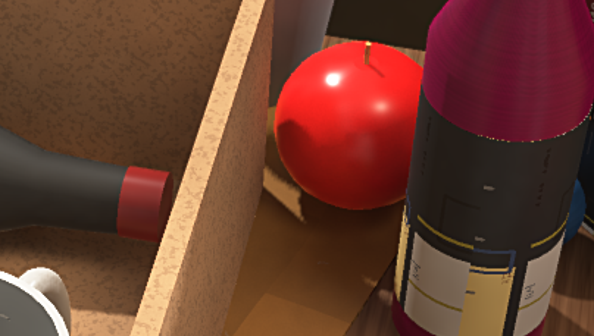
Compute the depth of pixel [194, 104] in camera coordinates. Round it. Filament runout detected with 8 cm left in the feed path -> Approximately 75 cm
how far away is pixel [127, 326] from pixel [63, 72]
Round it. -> Approximately 12 cm
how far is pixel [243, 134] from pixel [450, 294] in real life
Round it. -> Approximately 10 cm
